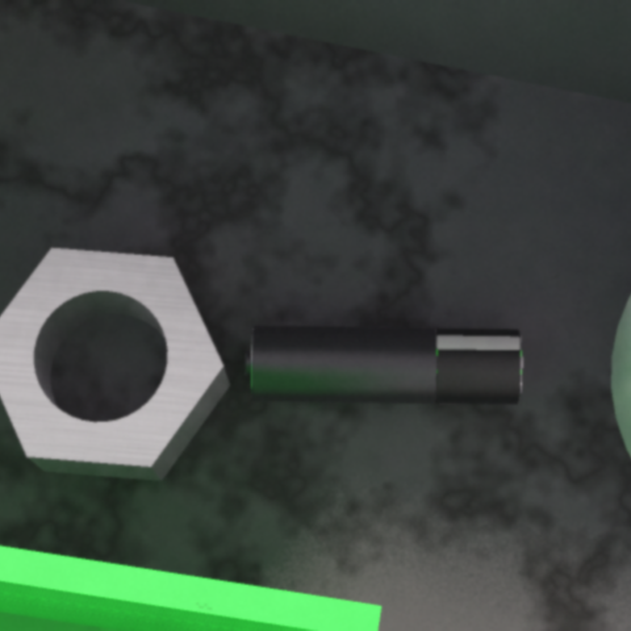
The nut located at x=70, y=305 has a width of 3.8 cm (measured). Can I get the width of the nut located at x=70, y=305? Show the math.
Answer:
Real size: about 3.8 cm (from the question)
Answer: 3.8 cm
